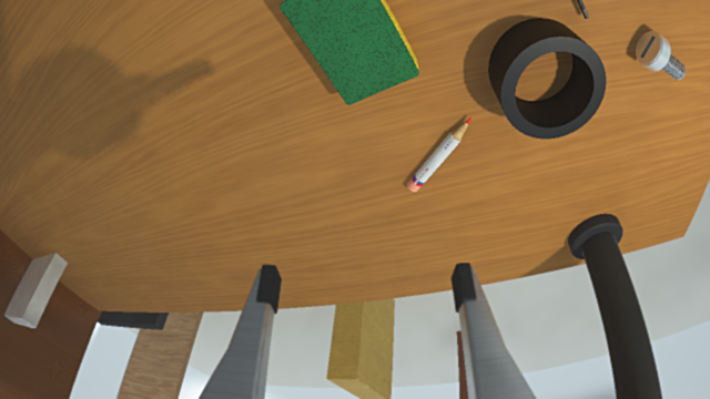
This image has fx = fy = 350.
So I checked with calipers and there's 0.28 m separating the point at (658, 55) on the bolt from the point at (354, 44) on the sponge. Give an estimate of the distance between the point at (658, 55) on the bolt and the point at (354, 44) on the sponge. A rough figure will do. 0.28 m
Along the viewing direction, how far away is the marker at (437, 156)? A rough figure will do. roughly 0.36 m
